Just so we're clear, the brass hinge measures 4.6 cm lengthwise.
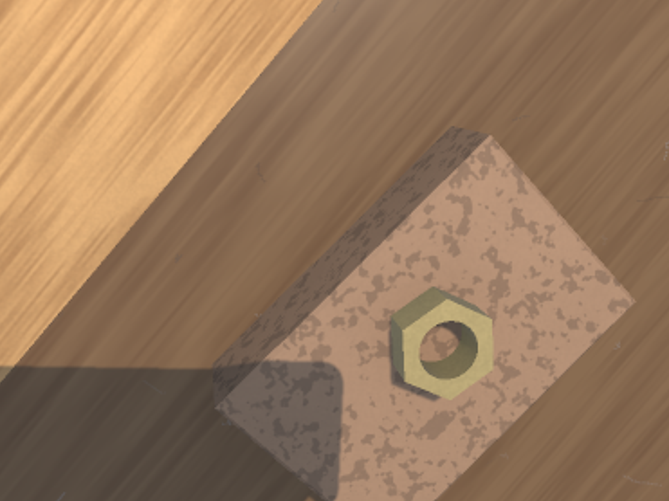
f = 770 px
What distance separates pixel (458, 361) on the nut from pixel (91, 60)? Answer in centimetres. Estimated: 8.6 cm.
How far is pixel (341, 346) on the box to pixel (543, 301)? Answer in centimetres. My estimate is 3.9 cm.
